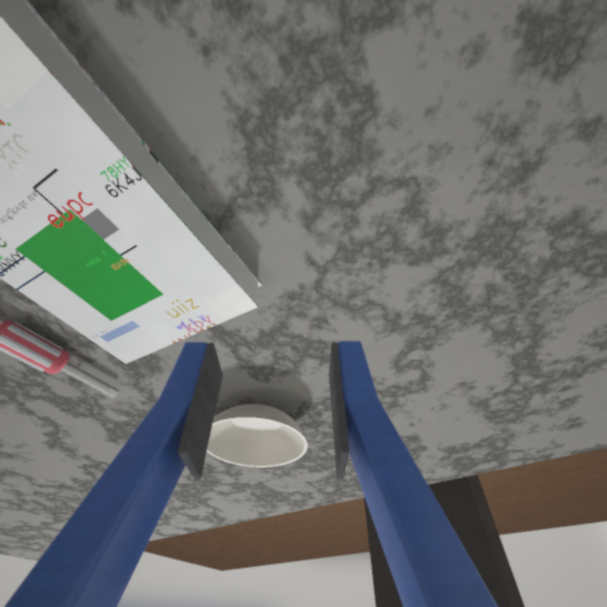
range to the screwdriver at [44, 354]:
298 millimetres.
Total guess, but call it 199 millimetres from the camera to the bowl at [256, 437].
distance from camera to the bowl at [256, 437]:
418 millimetres.
